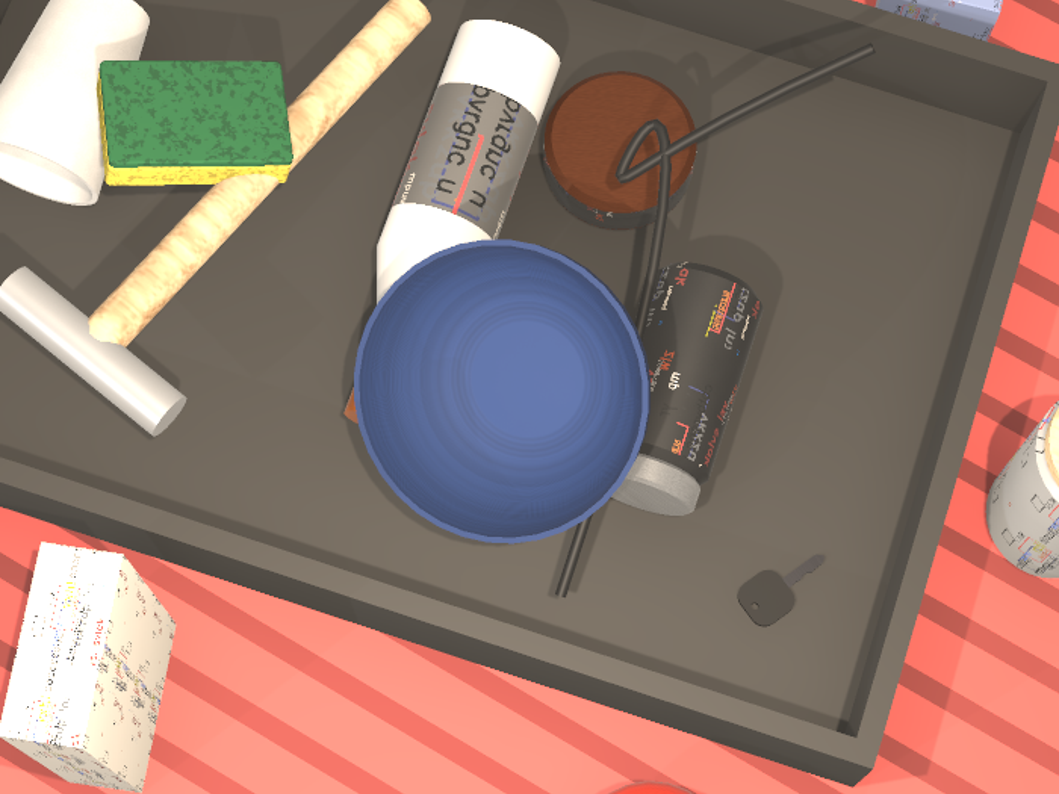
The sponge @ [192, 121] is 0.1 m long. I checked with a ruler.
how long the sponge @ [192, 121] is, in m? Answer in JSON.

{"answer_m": 0.1}

